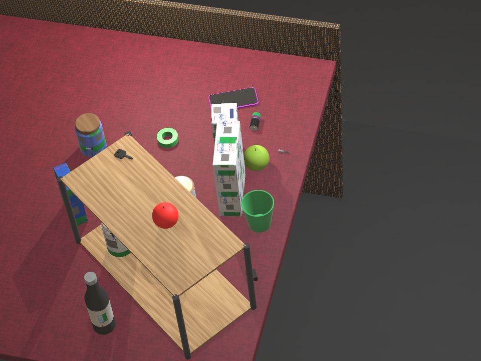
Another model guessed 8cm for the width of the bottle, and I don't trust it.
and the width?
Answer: 6cm
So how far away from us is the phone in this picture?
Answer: 388cm
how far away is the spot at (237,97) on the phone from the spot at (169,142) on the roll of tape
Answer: 26cm
